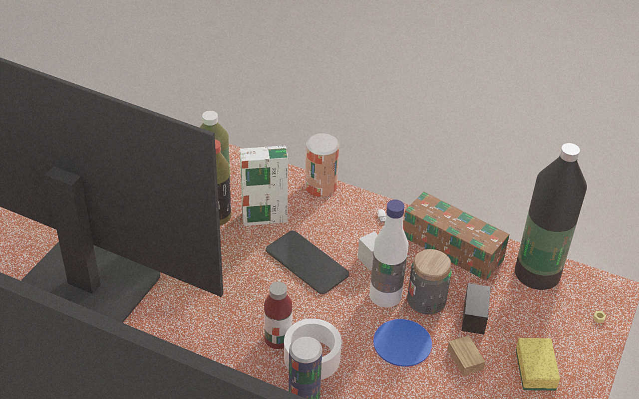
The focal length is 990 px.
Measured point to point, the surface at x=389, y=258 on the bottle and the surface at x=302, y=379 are 0.9 feet apart.
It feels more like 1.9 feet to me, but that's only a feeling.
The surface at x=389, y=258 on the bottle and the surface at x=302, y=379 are 0.9 feet apart.
